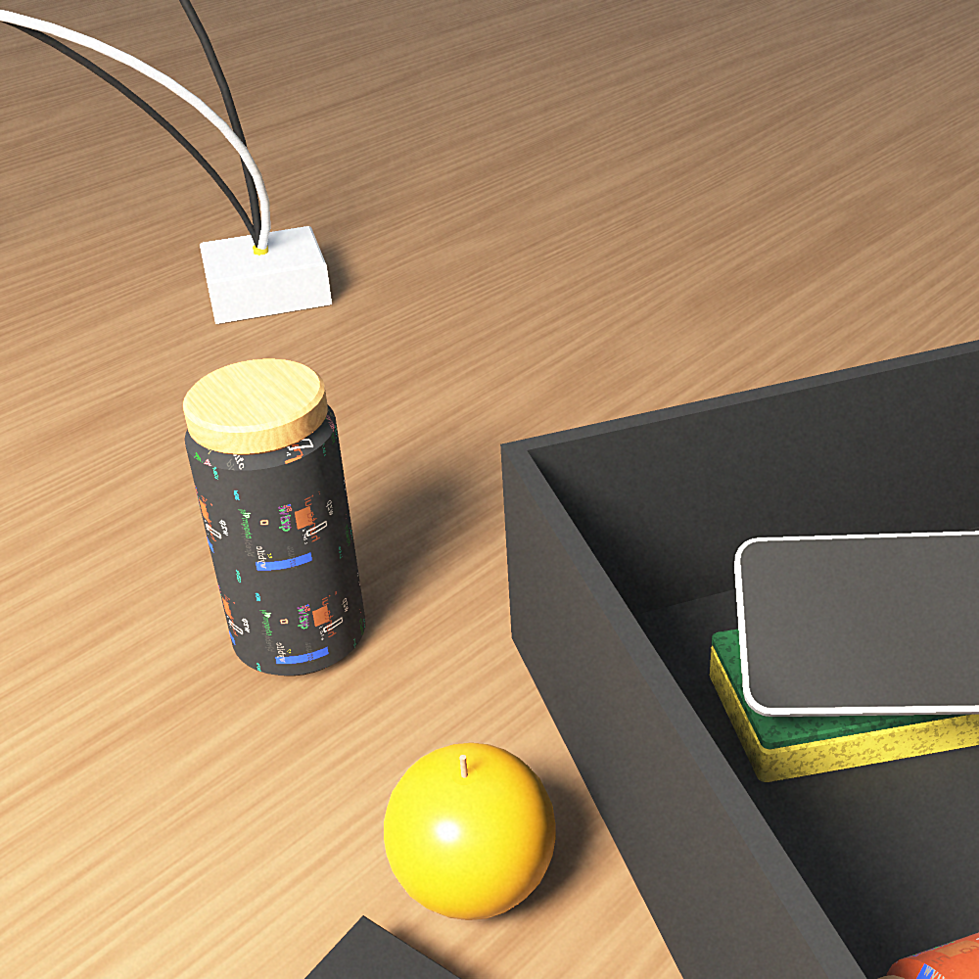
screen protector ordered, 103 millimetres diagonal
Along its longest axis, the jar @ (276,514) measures 158 millimetres.
